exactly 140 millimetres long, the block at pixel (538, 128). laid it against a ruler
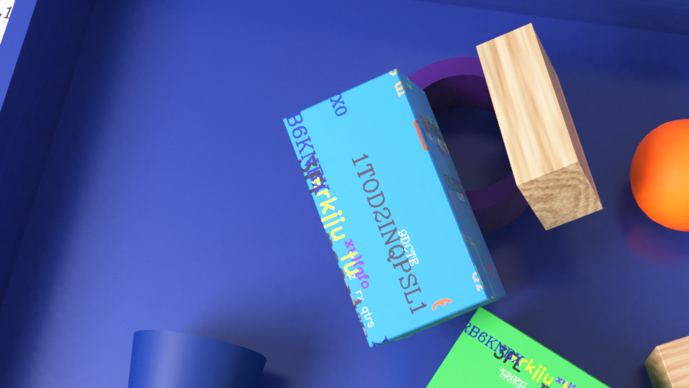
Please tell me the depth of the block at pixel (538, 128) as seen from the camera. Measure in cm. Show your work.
Real span ≈ 14.0 cm (from the question)
Opposite edges: (504, 34), (568, 221)
Apparent span = √((568 - 504)² + (221 - 34)²) = 198 px
Focal length ≈ 1050 px
Distance from the camera = focal length × real span / apparent span = 1050 × 14.0 / 198 = 74.2 cm
